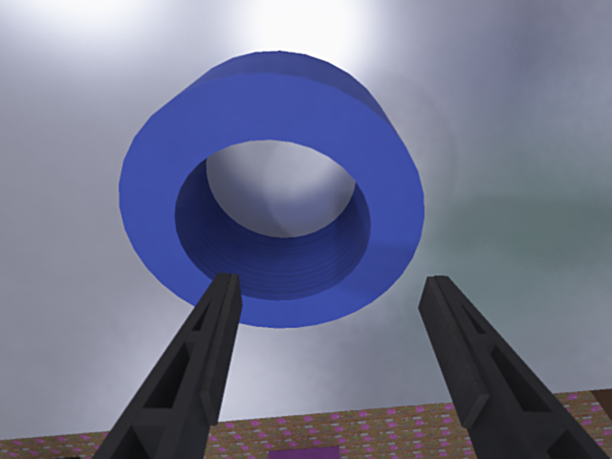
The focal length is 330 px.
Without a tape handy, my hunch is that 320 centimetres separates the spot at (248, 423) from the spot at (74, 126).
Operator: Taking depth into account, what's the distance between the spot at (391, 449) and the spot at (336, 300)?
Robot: 282.1 centimetres.
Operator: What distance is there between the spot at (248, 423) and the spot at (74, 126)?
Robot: 244.4 centimetres.
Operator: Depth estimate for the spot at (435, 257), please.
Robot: 19.9 centimetres.
